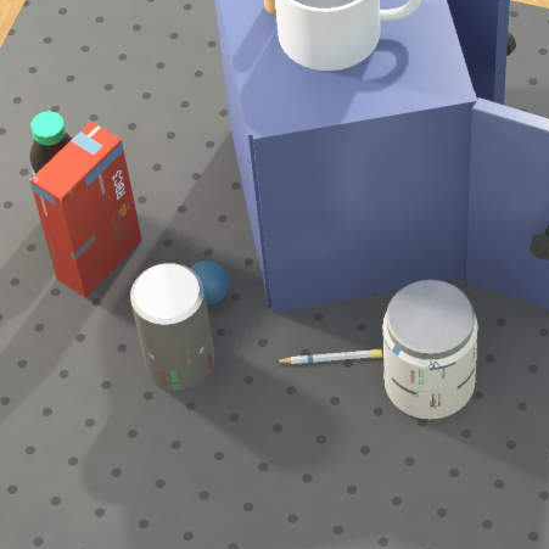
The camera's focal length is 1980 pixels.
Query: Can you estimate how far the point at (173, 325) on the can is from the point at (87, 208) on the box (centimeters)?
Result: 15 centimetres
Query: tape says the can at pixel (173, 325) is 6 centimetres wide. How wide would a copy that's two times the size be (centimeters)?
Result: 12 centimetres
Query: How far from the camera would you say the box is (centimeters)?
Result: 170 centimetres
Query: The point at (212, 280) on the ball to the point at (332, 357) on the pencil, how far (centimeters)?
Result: 13 centimetres
